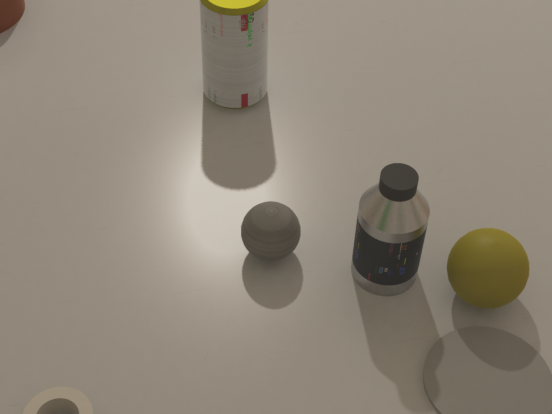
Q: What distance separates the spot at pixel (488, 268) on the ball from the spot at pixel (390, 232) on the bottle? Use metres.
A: Estimated: 0.083m.
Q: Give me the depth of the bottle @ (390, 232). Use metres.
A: Roughly 0.748m.
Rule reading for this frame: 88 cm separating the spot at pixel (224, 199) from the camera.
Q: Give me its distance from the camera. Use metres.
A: The camera is 0.88m from the spot at pixel (224, 199).
